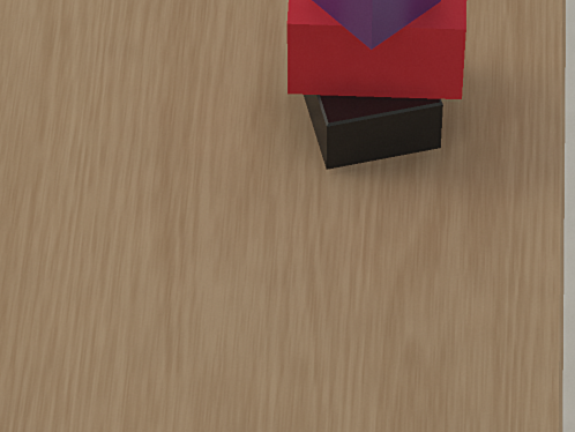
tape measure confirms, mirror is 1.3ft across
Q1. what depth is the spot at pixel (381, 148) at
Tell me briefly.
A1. Approximately 4.6ft.

